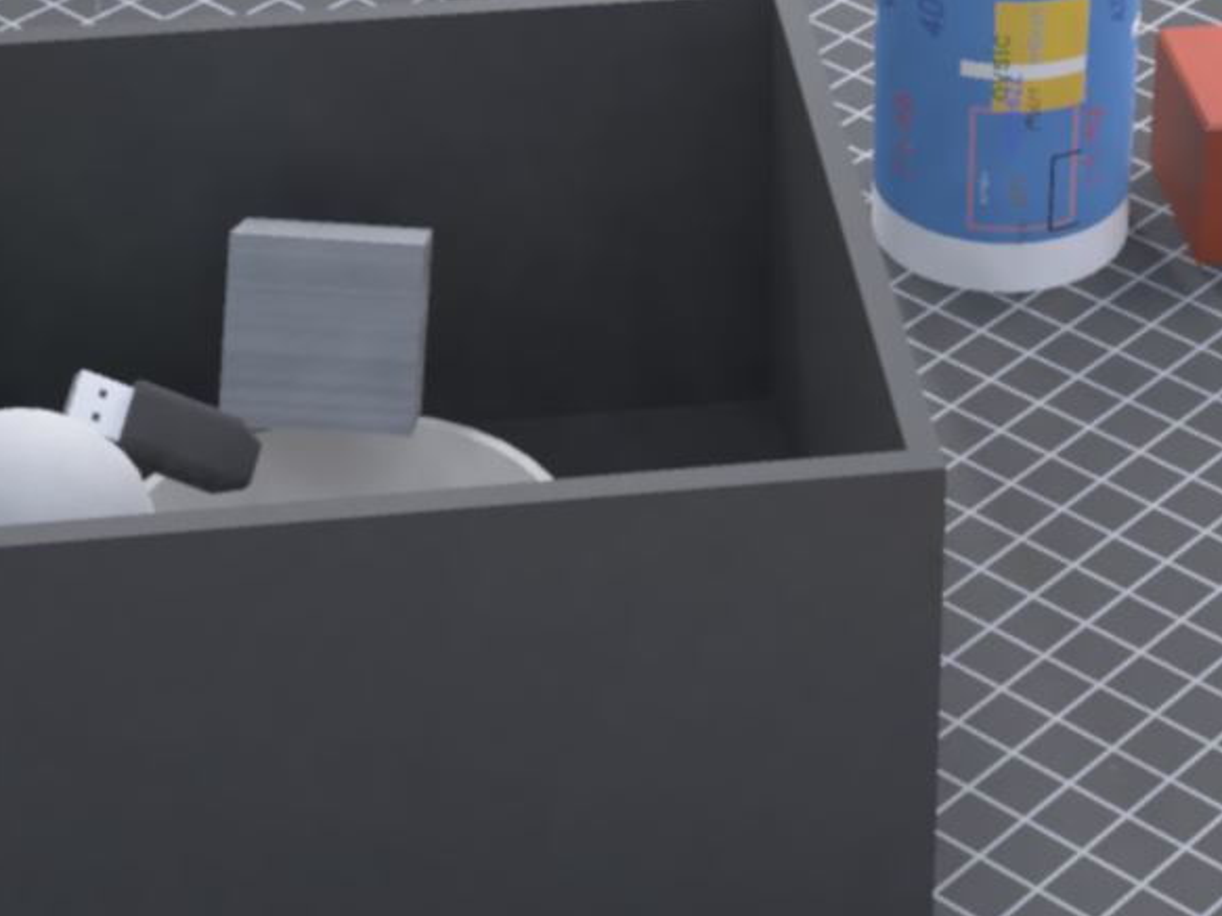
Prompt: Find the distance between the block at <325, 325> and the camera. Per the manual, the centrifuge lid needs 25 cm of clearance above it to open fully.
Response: ~86.8 cm

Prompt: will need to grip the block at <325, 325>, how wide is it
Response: ~4.4 cm

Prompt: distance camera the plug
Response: ~81.8 cm

